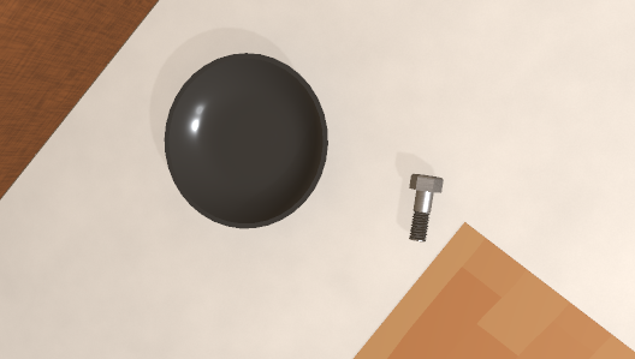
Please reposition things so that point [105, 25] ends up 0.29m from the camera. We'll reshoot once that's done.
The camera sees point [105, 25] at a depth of 0.69m.
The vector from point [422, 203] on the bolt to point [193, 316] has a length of 0.16m.
